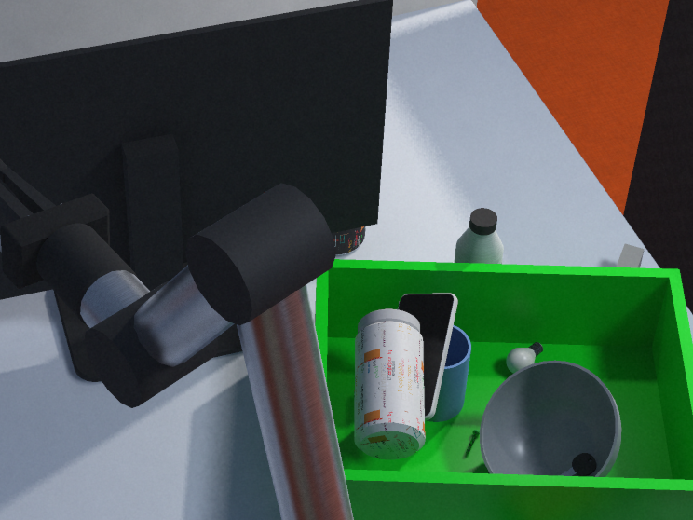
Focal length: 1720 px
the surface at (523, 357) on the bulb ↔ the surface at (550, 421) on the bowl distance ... 0.1 m
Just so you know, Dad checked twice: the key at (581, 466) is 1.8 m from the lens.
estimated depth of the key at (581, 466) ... 1.8 m
